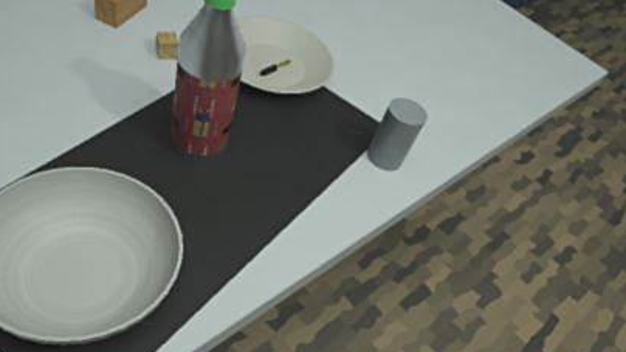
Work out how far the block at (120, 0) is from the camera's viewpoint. 718 mm
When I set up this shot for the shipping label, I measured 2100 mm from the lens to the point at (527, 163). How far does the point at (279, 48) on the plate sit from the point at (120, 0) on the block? 244 mm
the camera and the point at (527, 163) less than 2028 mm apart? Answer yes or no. no
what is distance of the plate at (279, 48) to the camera 876 mm
